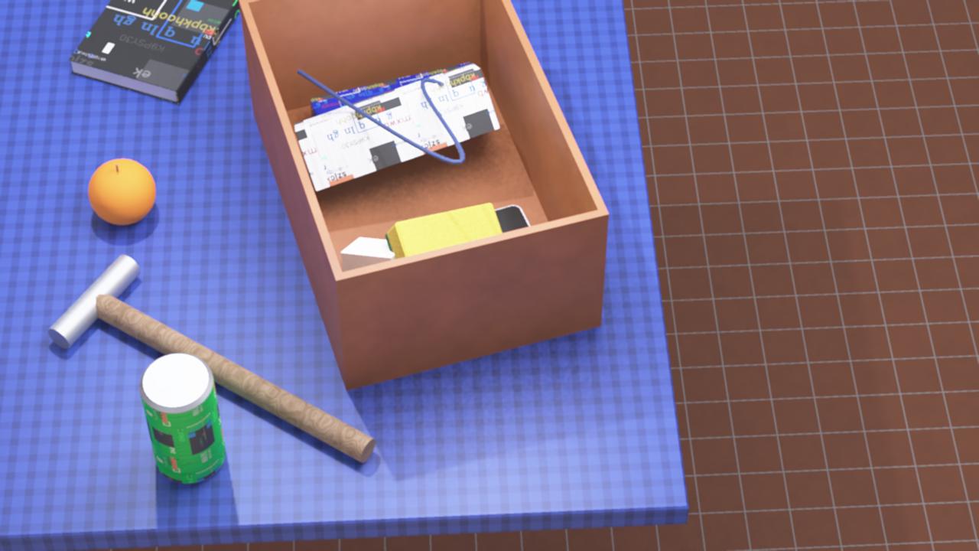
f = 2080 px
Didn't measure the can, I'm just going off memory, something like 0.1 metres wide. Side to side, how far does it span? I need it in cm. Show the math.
Depth ≈ 187.6 cm
Edge pixels: (148, 426), (218, 410)
Size in the image = √((218 - 148)² + (426 - 410)²) = 72 px
Real size = depth × size in the image / focal length = 187.6 × 72 / 2080 = 6.5 cm
